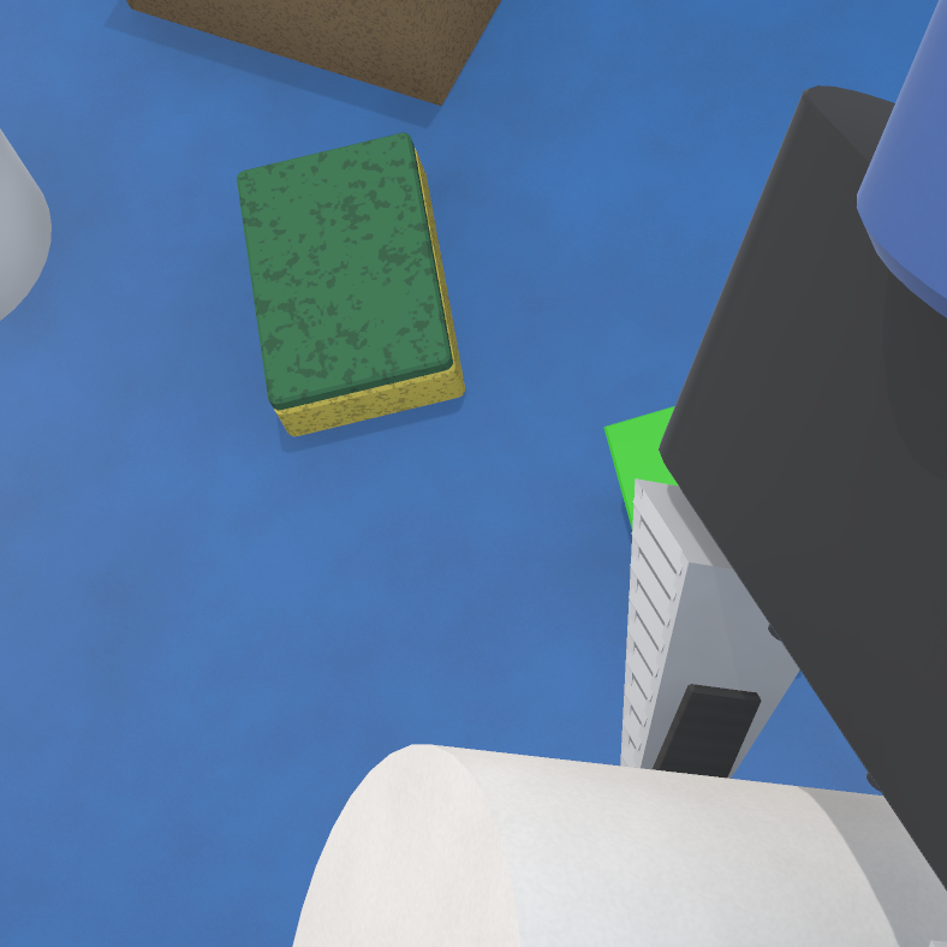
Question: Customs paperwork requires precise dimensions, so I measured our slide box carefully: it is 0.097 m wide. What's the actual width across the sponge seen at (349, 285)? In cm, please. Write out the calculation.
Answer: Distance ~ 83.9 cm
Edge pixels: (255, 301), (442, 267)
Span in the image = sqrt((442 - 255)**2 + (301 - 267)**2) = 190 px
Focal length ~ 2680 px
Real span = distance * span in the image / focal length = 83.9 * 190 / 2680 = 5.9 cm
